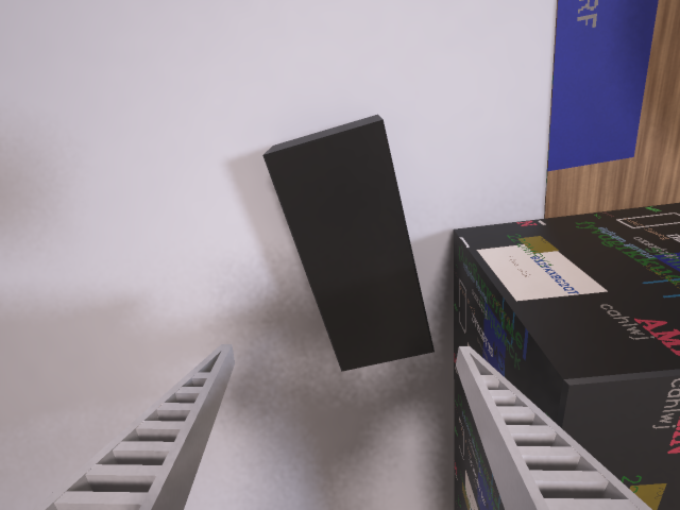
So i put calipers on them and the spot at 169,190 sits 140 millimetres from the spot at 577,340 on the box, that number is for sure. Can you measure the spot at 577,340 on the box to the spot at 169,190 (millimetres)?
140 millimetres
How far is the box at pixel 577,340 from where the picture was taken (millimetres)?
~82 millimetres
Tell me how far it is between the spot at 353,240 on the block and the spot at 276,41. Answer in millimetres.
~70 millimetres
